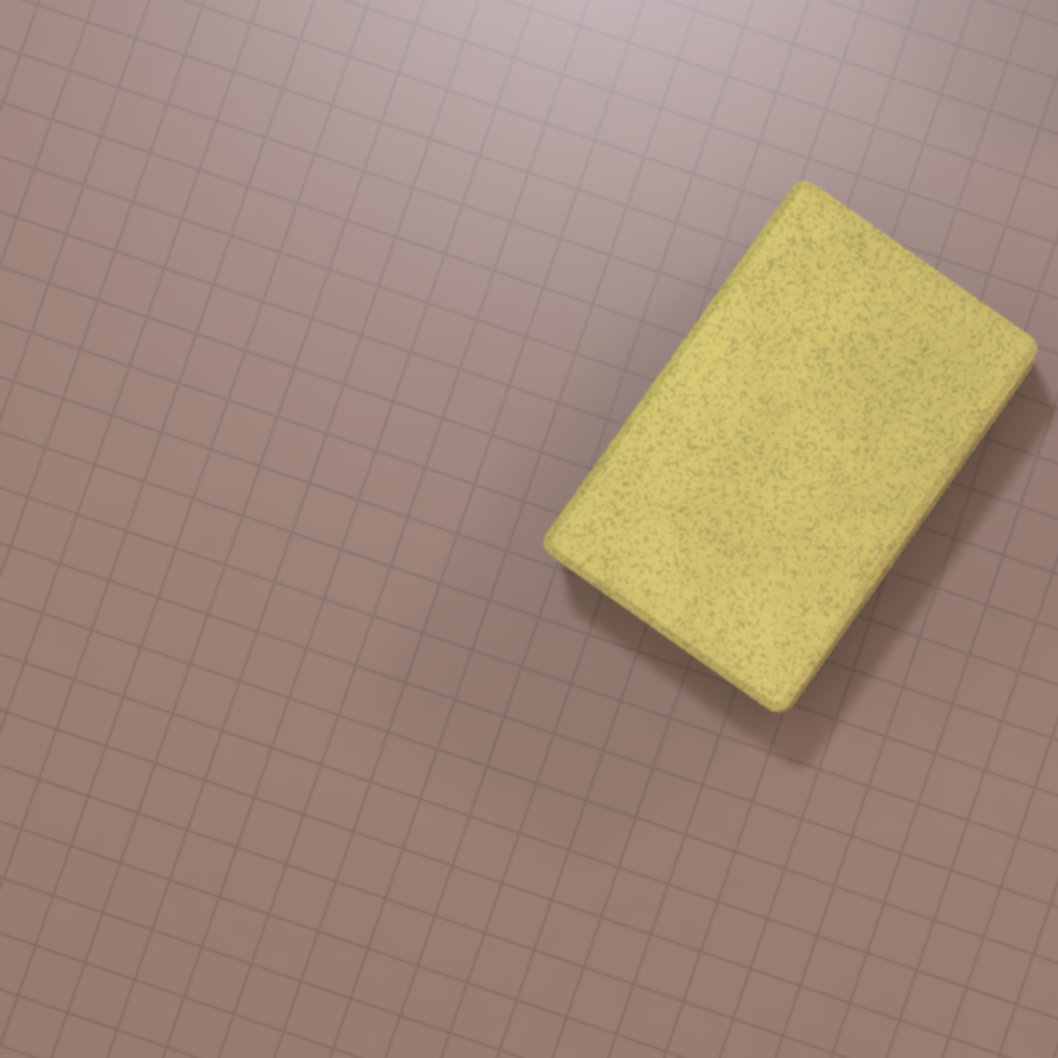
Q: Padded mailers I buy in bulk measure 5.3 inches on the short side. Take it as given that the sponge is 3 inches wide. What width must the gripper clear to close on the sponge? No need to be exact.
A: 3 inches.
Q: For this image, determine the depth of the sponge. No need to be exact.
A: 43 inches.
